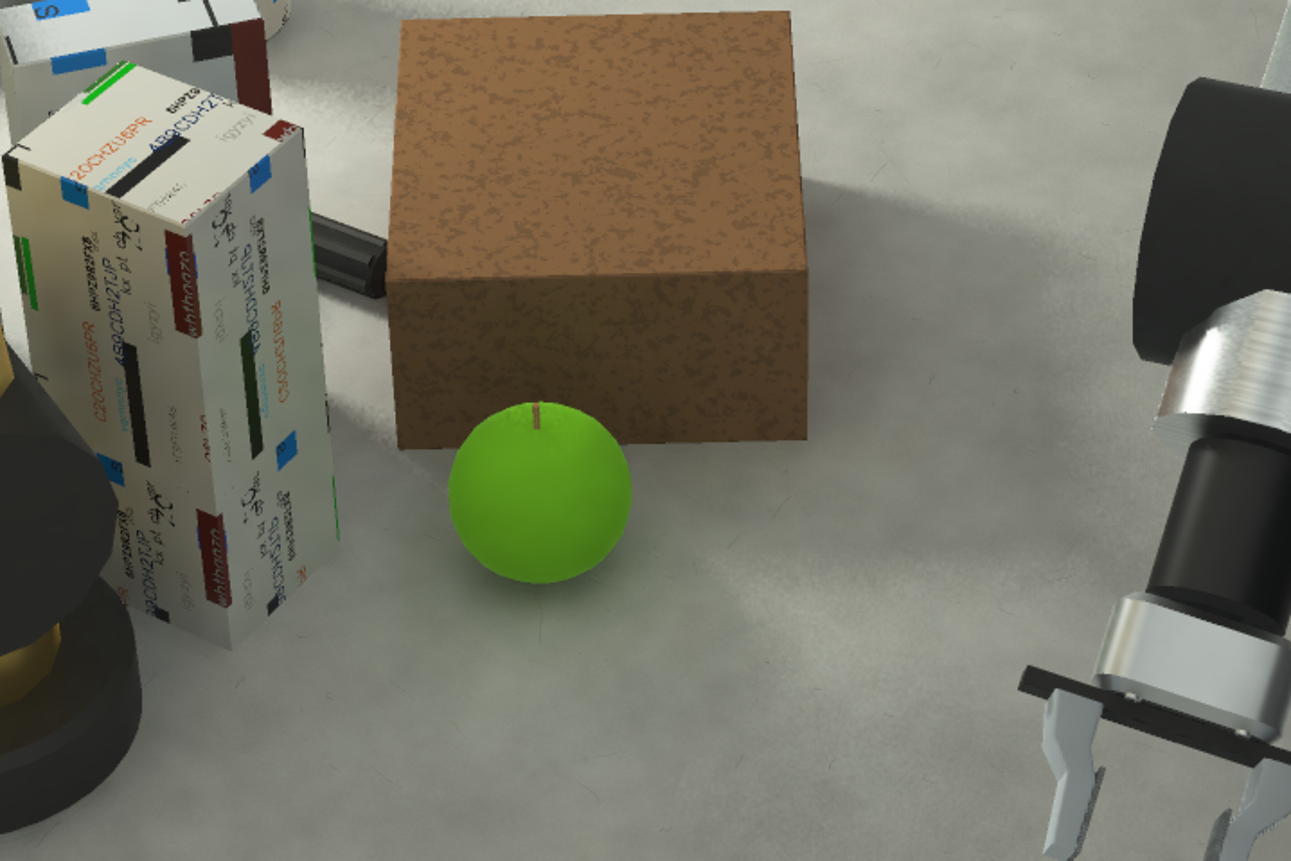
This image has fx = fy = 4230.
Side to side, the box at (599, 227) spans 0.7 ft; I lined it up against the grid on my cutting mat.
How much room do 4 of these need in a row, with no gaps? 2.8 ft
